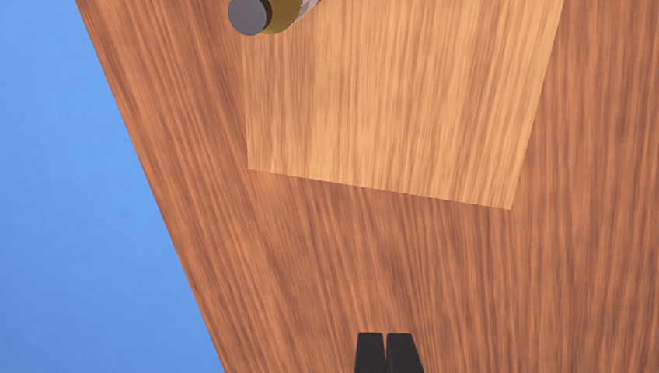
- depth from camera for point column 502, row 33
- The depth is 19 in.
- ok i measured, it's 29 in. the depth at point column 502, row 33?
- It's 29 in, as stated.
